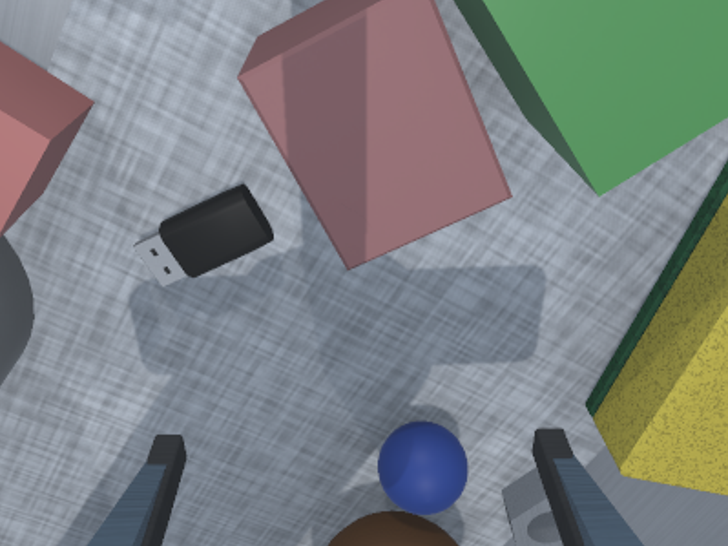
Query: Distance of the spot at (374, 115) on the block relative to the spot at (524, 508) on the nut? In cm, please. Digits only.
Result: 15.8
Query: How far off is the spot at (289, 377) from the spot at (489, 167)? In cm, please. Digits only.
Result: 10.6
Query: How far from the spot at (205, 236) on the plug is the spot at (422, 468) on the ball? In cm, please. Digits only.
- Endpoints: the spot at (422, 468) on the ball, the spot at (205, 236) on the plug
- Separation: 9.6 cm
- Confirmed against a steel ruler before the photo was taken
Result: 9.6
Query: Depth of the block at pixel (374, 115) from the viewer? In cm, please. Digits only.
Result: 12.4
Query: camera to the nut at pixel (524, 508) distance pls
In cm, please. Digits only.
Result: 22.9
